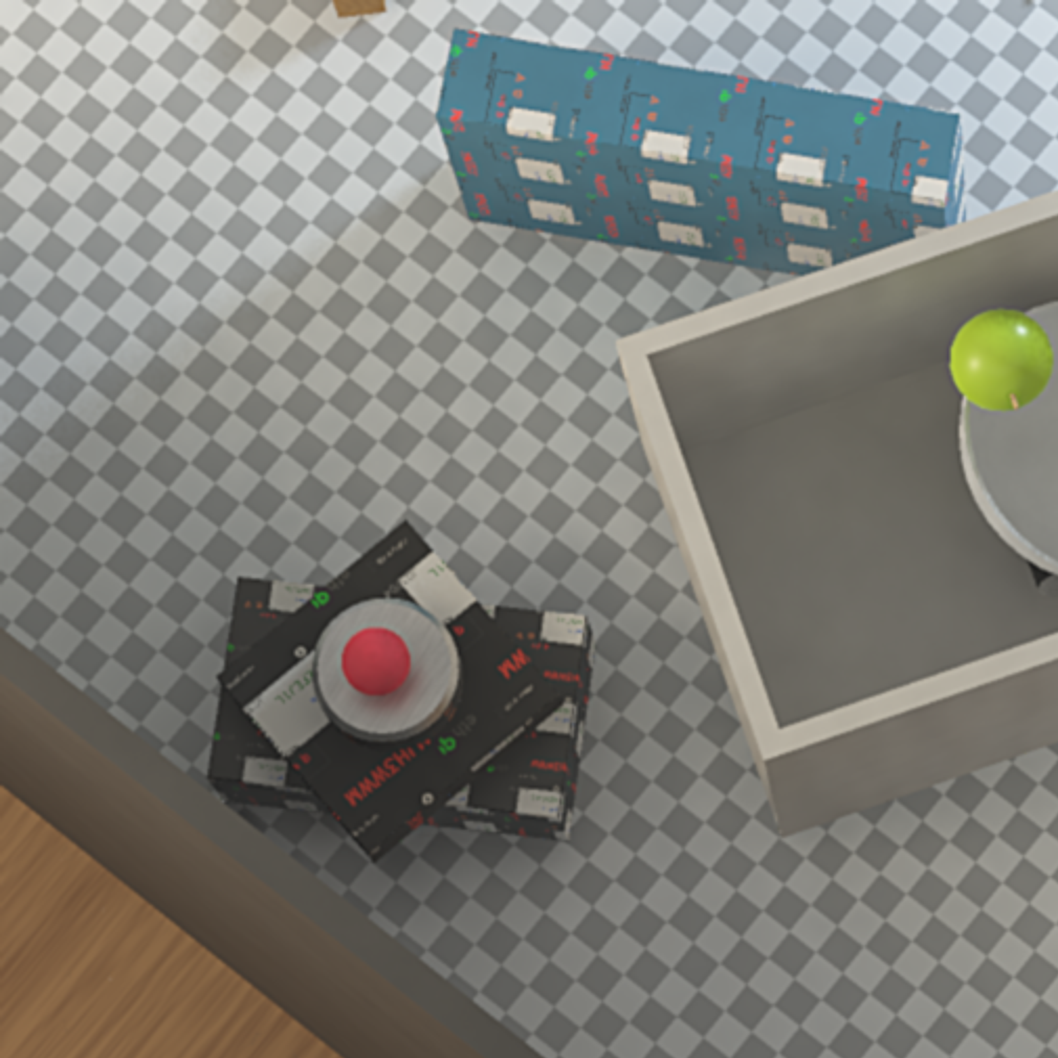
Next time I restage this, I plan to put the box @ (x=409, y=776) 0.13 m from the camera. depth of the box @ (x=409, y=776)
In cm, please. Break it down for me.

Physical size ≈ 14.5 cm
Edge pixels: (294, 770), (485, 609)
Apparent size = √((485 - 294)² + (770 - 609)²) = 250 px
Focal length ≈ 5640 px
Distance from the camera = focal length · physical size / apparent size = 5640 · 14.5 / 250 = 327.1 cm
